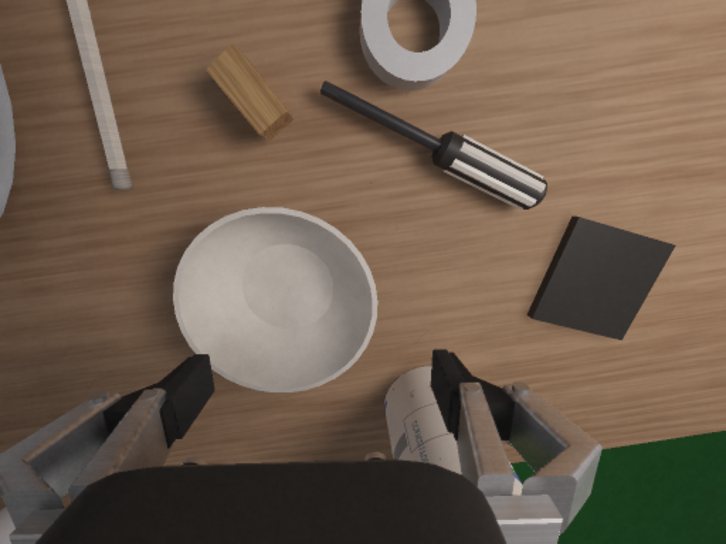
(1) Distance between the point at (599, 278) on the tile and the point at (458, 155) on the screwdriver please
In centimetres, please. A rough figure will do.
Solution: 14
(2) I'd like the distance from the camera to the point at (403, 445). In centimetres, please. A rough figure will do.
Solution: 18
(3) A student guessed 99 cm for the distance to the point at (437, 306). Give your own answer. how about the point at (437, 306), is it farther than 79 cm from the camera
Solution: no
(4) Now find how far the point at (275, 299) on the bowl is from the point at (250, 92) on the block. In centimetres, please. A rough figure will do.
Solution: 12
